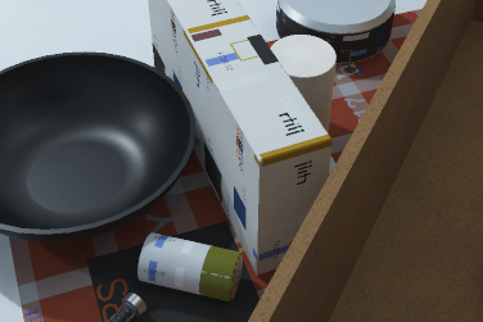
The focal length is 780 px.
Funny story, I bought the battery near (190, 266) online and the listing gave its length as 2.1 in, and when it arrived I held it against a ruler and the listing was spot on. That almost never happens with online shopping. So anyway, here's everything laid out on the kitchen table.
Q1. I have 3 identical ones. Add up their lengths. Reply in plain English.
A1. It works out to 6.3 in.

